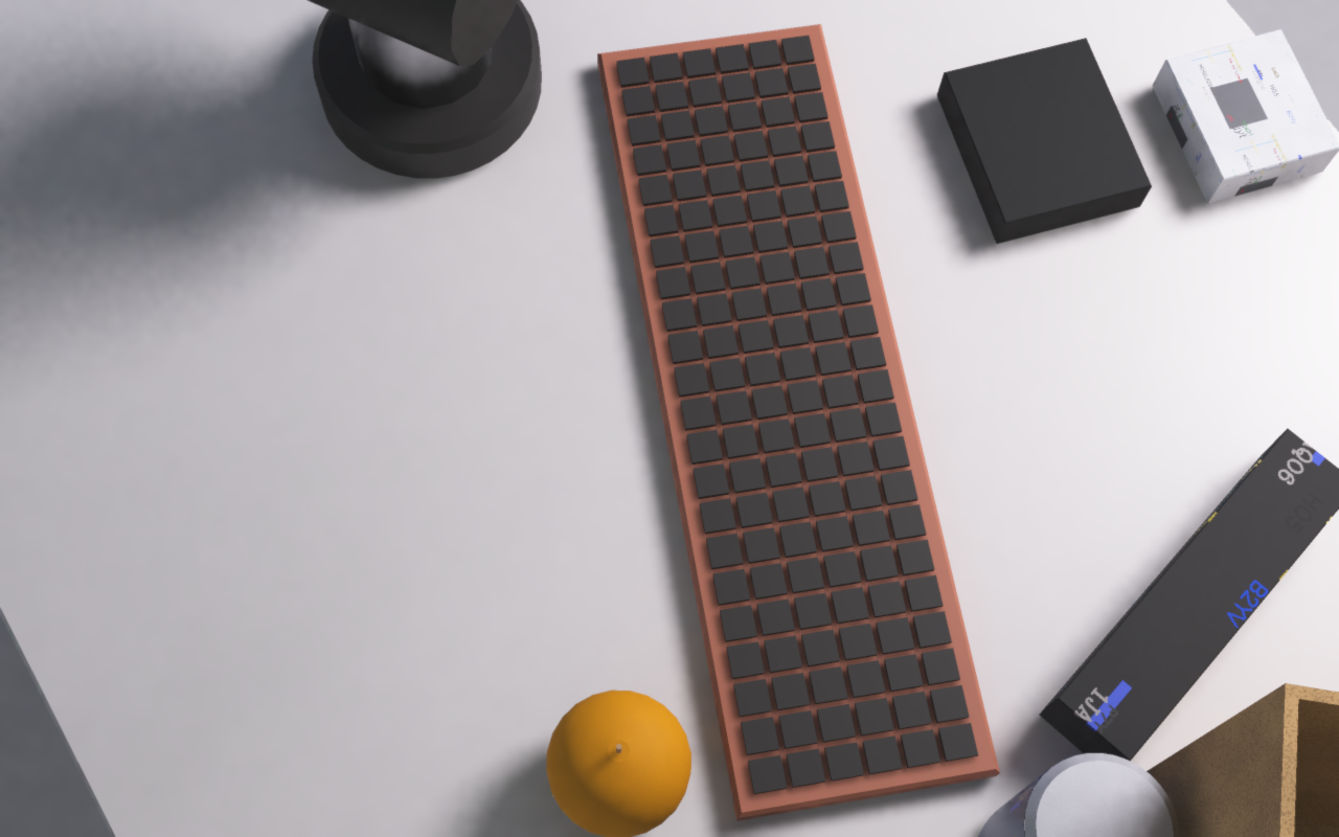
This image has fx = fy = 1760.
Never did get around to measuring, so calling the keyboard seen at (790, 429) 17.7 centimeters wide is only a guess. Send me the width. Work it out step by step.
Depth ≈ 92.1 cm
Edge pixels: (666, 439), (909, 394)
Span in pixels = sqrt((909 - 666)^2 + (439 - 394)^2) = 247 px
True span = depth * span in pixels / focal length = 92.1 * 247 / 1760 = 12.9 cm
